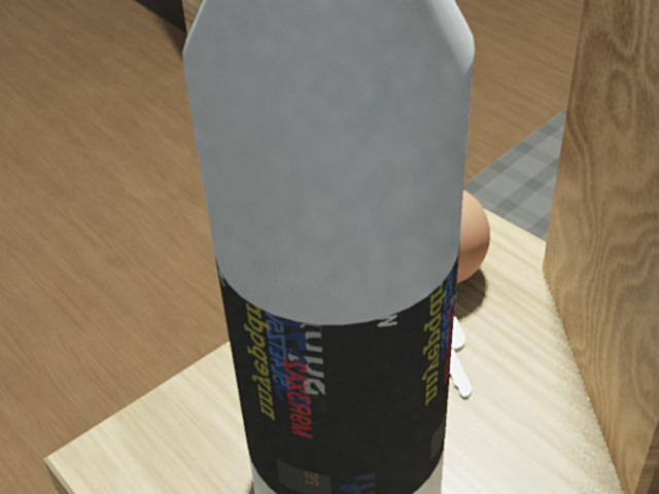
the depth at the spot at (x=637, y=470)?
~41 cm
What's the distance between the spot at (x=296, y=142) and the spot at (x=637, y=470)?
~24.4 cm
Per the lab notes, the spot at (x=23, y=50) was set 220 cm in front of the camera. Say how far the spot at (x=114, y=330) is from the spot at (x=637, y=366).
~122.3 cm
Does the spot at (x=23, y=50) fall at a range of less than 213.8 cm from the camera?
no
